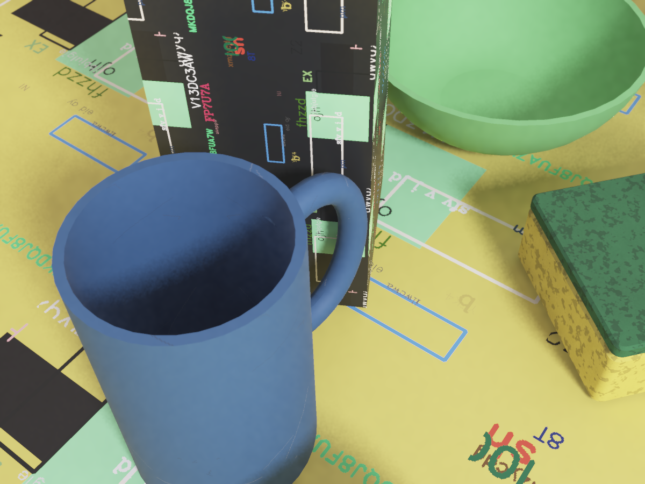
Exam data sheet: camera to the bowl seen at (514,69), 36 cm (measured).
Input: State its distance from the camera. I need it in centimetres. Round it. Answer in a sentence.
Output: The stated value is 36 cm.
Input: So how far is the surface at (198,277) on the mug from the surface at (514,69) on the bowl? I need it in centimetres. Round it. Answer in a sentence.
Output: I get 19 cm.
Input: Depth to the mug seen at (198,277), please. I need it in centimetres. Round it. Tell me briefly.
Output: 24 cm.
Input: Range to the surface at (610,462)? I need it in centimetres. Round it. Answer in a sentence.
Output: It's 24 cm away.
